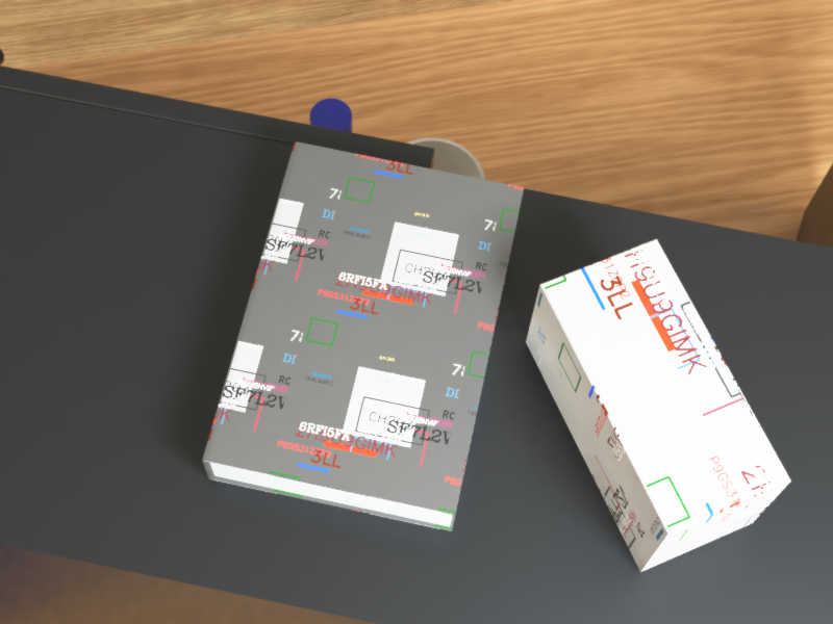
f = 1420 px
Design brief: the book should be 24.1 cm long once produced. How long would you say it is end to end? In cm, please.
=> 18.3
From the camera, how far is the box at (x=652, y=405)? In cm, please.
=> 65.7
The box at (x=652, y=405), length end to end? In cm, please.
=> 14.7
